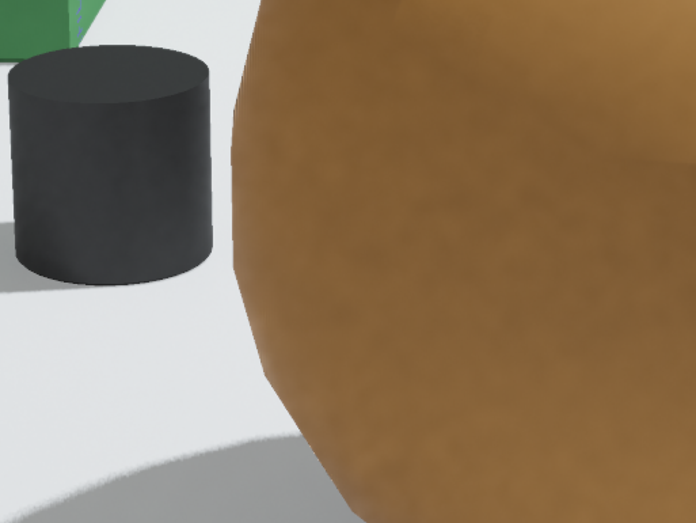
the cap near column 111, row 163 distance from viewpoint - 285 mm
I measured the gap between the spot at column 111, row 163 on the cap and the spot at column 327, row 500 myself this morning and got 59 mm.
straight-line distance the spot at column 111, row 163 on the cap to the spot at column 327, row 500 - 59 mm
